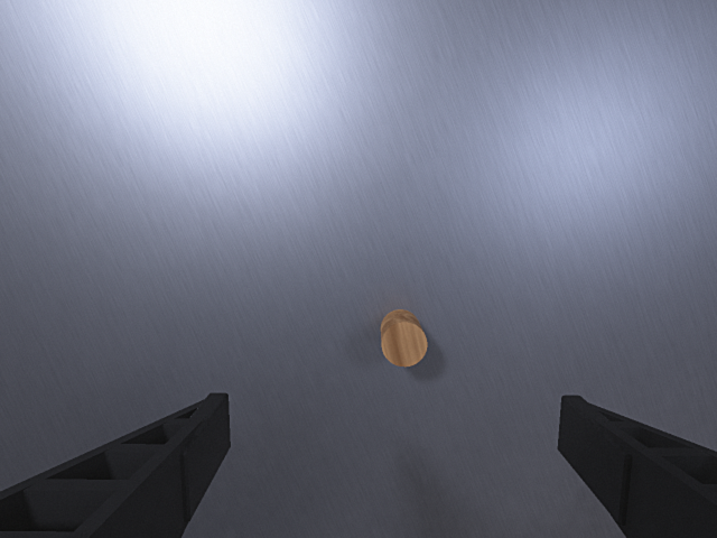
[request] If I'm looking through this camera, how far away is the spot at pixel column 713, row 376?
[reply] 260mm
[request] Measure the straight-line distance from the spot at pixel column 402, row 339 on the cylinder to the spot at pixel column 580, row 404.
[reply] 119mm
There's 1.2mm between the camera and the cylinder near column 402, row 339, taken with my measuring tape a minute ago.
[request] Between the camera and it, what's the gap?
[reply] It looks closer to 229mm, so I'd double-check that 1.2mm.
